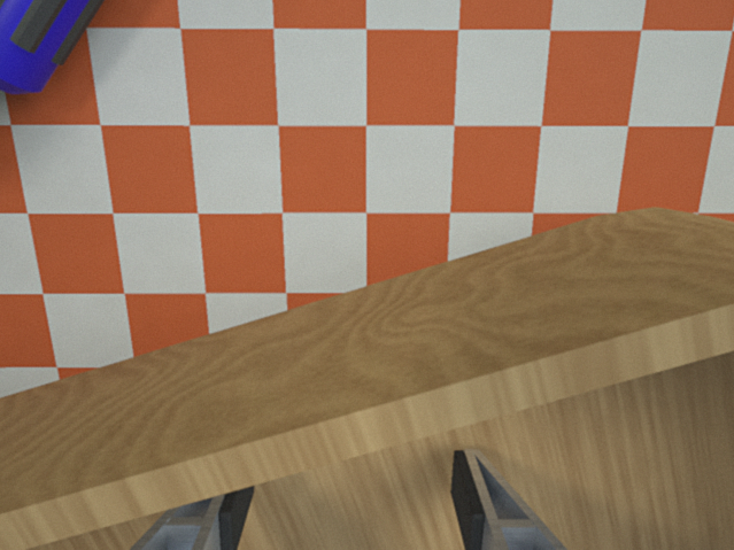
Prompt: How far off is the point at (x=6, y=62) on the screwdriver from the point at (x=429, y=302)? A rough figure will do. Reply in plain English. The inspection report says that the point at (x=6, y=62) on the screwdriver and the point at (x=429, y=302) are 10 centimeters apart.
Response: Straight line: 10 centimeters.

